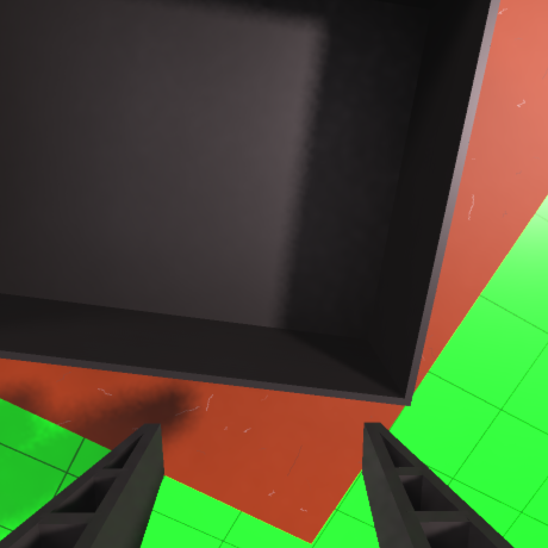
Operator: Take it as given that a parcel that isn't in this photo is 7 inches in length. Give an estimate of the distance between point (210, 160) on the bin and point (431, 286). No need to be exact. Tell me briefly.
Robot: I'd say 4 inches.
